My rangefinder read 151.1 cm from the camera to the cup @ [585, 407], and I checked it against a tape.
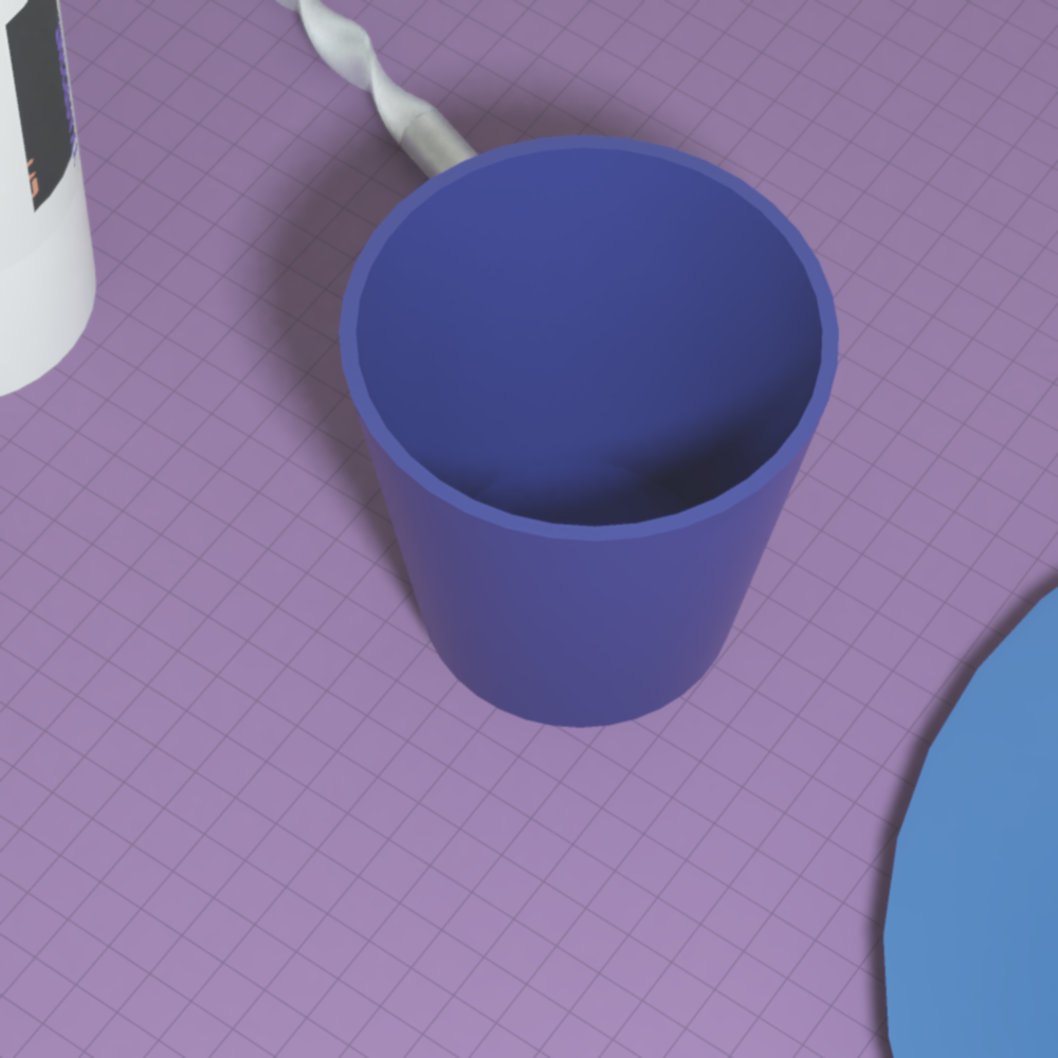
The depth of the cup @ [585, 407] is 151.1 cm.
